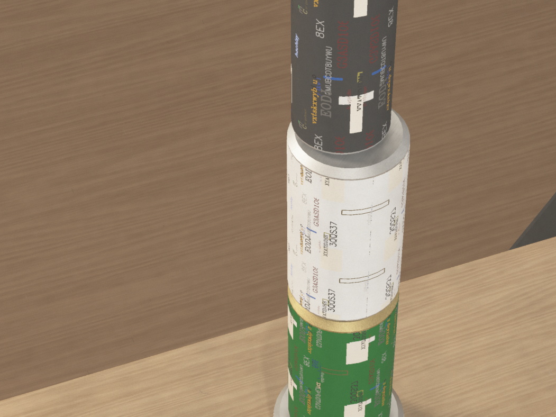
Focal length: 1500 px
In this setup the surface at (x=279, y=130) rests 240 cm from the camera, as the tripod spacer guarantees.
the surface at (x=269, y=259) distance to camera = 220.4 cm
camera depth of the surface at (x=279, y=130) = 240 cm
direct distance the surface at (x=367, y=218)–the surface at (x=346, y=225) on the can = 1.1 cm
